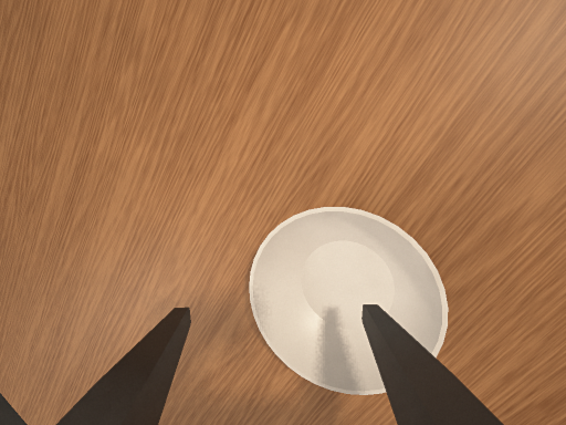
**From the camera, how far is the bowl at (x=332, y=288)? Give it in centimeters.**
Maybe 23.9cm.

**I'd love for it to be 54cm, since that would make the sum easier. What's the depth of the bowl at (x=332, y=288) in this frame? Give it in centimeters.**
23.9cm.

